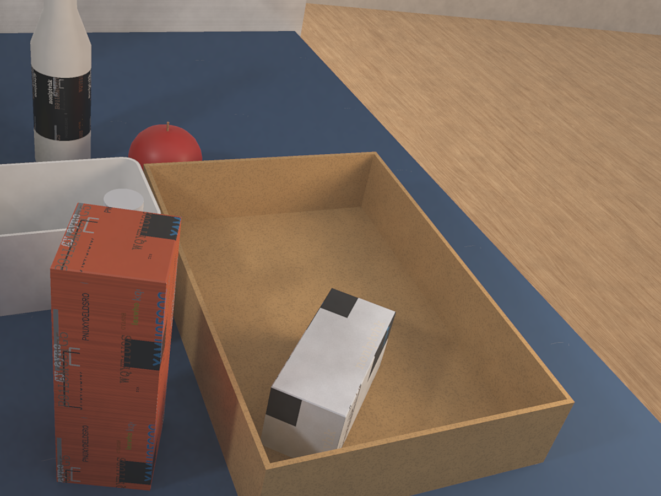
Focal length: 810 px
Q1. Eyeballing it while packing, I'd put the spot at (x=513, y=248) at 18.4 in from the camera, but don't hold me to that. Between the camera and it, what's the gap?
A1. Its depth is about 81.8 in.

